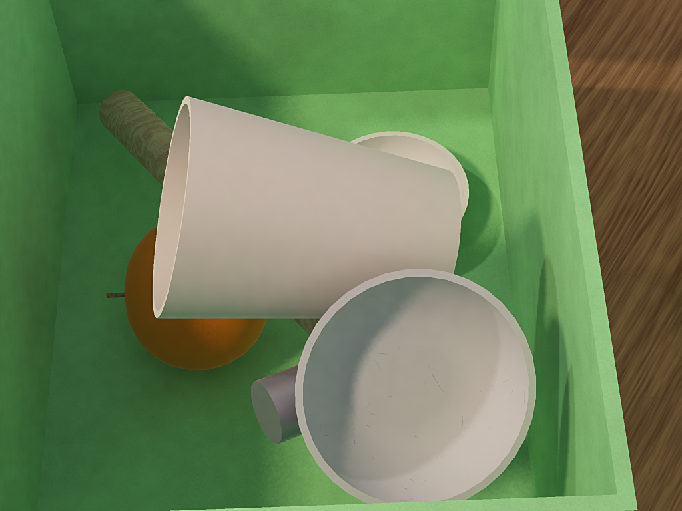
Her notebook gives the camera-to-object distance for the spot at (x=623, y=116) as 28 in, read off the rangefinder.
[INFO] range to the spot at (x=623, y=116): 28 in
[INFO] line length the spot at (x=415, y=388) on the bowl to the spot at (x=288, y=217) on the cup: 2.9 in
